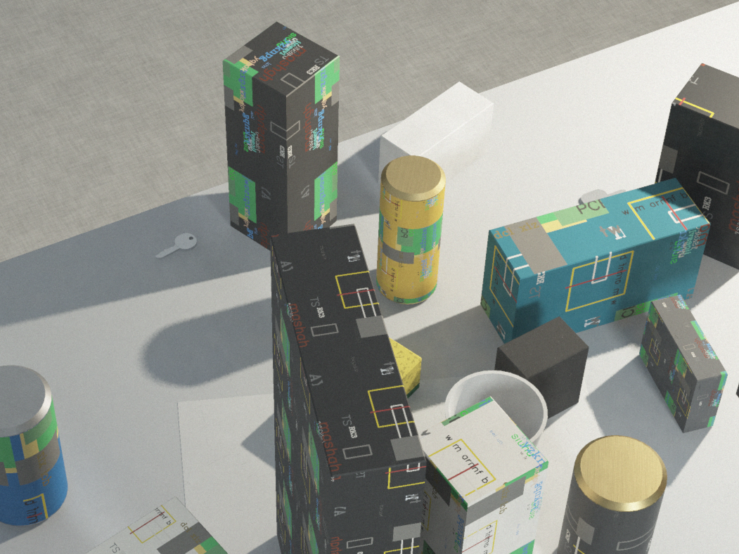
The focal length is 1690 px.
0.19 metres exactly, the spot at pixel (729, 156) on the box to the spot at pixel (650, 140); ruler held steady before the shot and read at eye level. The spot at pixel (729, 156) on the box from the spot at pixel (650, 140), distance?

0.19 metres.

